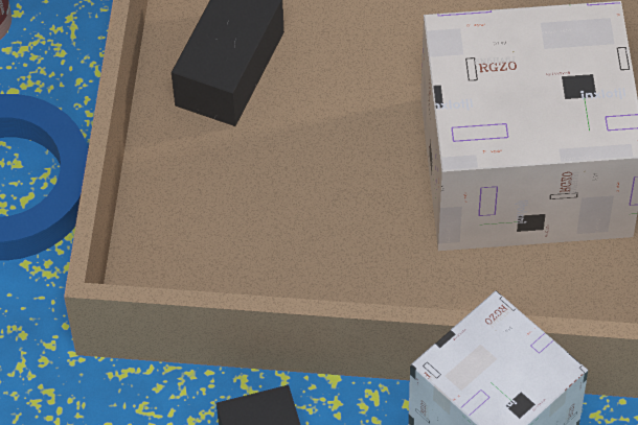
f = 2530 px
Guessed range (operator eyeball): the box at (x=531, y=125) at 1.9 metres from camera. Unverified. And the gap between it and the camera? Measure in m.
1.55 metres
